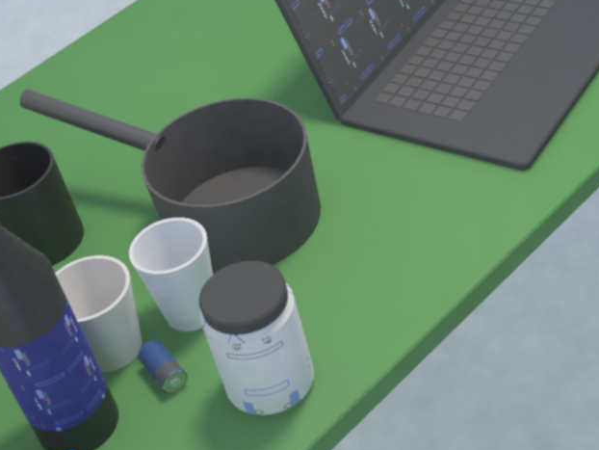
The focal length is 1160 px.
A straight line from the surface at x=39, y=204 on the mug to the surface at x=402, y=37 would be 47.8 cm long.
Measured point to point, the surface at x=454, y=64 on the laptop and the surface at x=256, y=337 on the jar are 51.6 cm apart.
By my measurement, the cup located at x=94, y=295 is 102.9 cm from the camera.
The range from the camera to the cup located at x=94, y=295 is 102.9 cm.
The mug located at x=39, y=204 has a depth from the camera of 108.6 cm.
